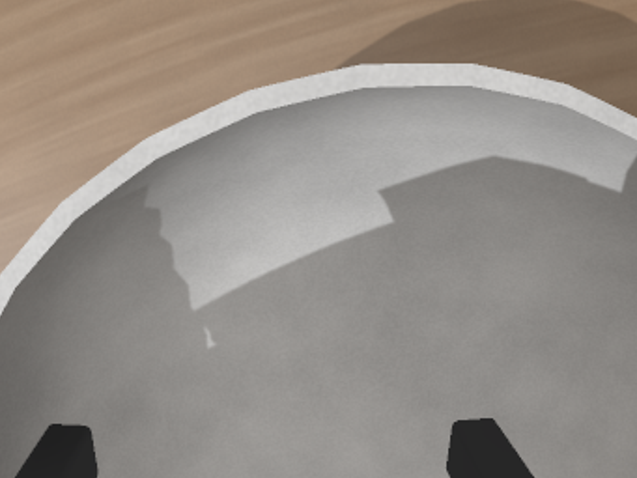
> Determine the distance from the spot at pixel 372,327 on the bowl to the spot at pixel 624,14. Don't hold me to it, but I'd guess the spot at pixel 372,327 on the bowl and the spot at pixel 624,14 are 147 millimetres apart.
112 millimetres.
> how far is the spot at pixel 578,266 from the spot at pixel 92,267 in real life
105 millimetres.
